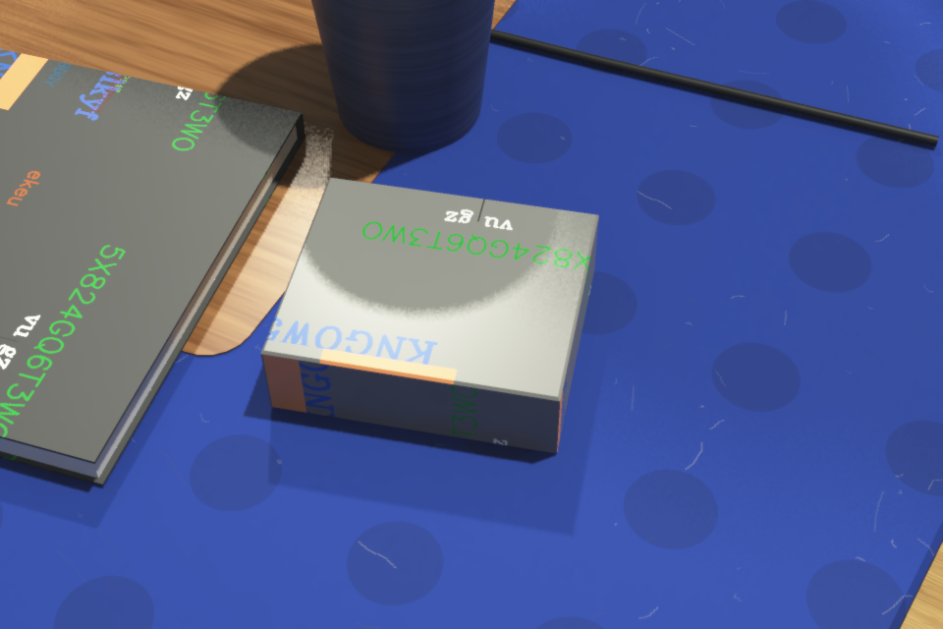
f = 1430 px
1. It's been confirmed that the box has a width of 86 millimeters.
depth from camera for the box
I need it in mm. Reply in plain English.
In camera coordinates, the box has a depth of 407 millimeters.
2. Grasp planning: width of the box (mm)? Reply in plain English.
The physical width of the box comes out to 86 millimeters.
